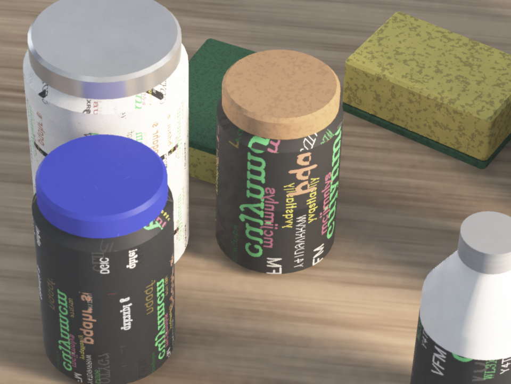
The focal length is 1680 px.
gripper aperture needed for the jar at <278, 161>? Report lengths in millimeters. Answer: Around 69mm.
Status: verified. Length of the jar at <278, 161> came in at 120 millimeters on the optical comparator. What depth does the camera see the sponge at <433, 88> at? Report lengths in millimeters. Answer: Around 971mm.
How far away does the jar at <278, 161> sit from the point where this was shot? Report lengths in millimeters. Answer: Around 848mm.
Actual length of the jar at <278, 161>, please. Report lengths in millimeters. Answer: 120mm.
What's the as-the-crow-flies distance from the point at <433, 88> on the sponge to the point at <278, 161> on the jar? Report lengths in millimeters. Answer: Around 159mm.
